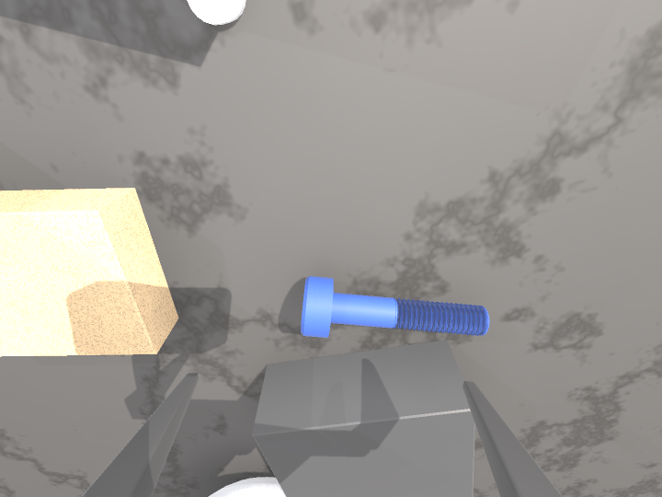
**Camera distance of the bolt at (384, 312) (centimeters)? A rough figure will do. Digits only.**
16

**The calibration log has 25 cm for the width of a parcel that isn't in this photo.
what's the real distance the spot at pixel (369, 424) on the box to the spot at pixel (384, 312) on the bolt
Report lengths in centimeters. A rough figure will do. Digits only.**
6

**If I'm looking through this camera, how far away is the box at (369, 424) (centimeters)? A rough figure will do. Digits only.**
16

